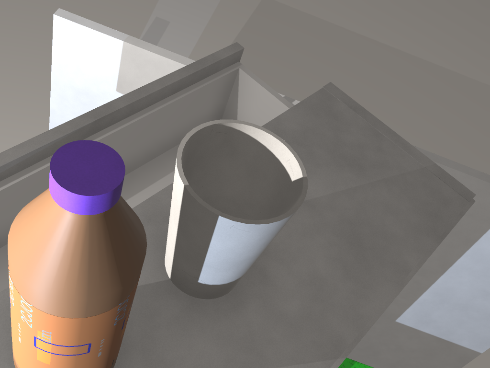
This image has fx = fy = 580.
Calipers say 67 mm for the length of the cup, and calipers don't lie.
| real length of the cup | 67 mm |
